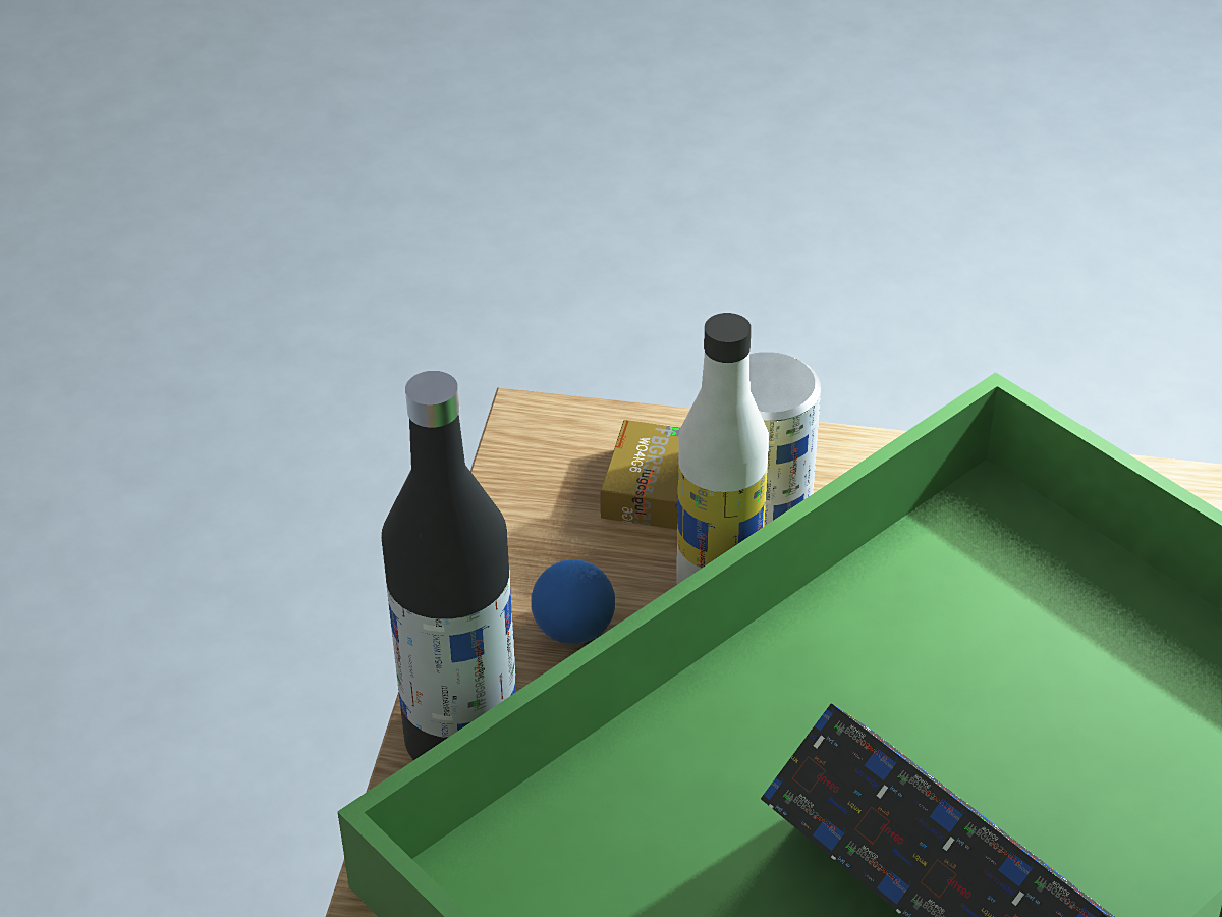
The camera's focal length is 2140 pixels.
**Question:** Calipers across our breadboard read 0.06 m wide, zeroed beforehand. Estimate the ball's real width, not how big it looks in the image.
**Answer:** 0.06 m.

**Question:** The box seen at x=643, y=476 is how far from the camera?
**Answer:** 1.56 m.

